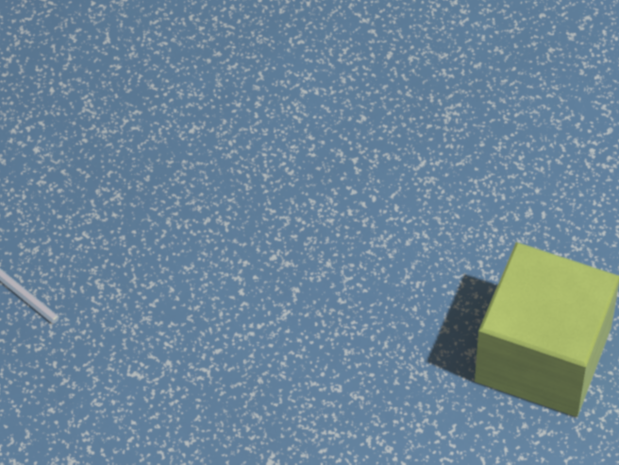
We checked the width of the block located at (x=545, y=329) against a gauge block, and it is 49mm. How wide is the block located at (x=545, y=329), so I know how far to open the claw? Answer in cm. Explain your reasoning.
Actual size = 4.9 cm (as stated)
So the width is 4.9 cm.
